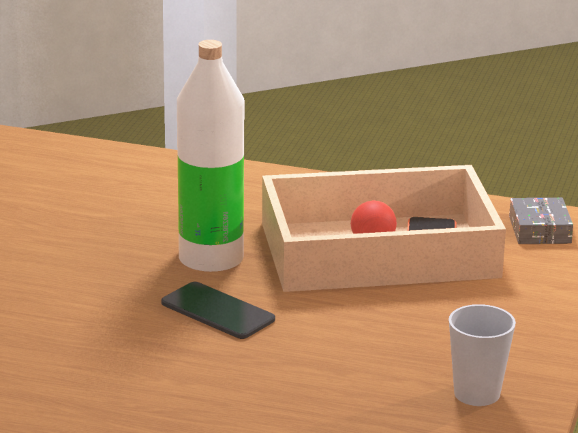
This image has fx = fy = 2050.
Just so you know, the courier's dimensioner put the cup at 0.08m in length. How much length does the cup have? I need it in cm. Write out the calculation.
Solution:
Real size ≈ 8.0 cm, as given
No estimate is needed, so the answer is 8.0 cm.
